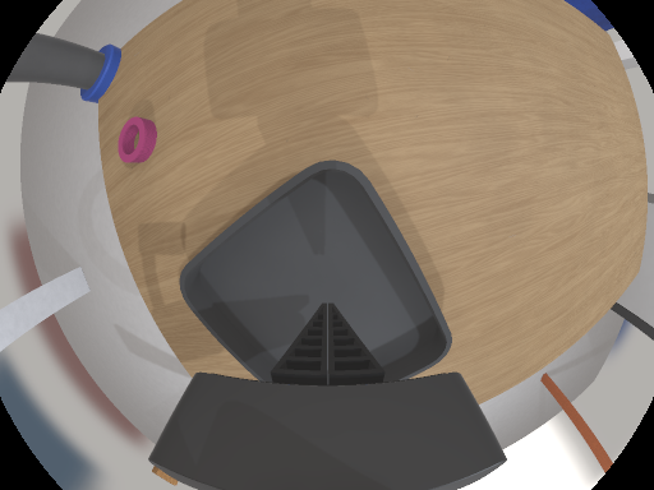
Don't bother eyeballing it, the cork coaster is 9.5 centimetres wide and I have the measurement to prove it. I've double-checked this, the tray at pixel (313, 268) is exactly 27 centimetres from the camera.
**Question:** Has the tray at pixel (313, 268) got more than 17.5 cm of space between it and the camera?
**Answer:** yes

